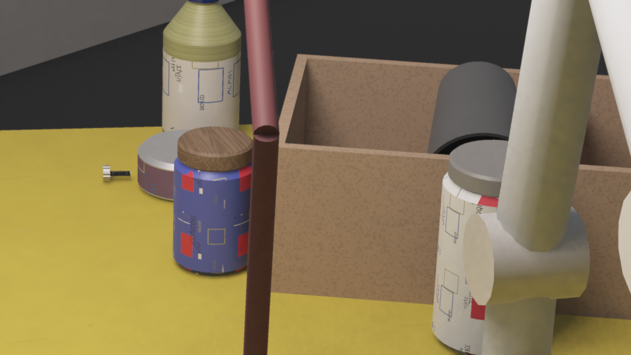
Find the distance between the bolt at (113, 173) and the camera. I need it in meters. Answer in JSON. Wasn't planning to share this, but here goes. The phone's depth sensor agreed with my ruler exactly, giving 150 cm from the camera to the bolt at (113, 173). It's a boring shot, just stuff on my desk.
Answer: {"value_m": 1.5}
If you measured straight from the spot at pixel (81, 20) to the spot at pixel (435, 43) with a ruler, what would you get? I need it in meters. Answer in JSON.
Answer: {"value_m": 0.76}
